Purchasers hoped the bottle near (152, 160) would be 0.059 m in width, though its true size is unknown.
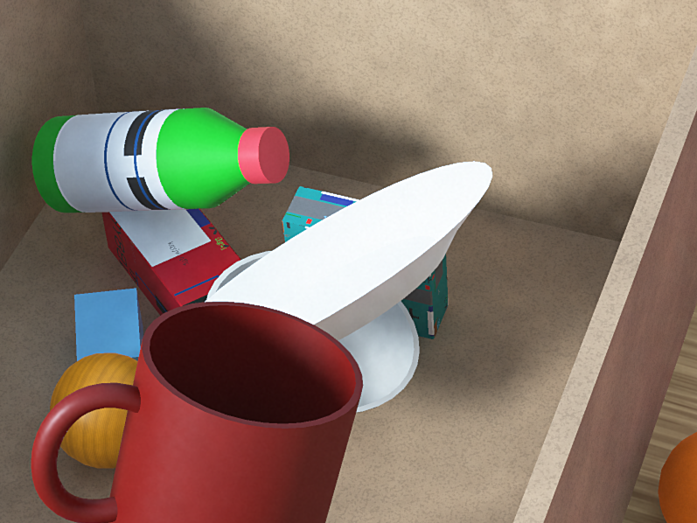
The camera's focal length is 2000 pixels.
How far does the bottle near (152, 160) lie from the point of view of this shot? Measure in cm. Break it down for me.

True size: about 5.3 cm
Edge pixels: (158, 110), (162, 209)
Size in the image = sqrt((162 - 158)^2 + (209 - 110)^2) = 99 px
Distance = focal length * true size / size in the image = 2000 * 5.3 / 99 = 107.1 cm
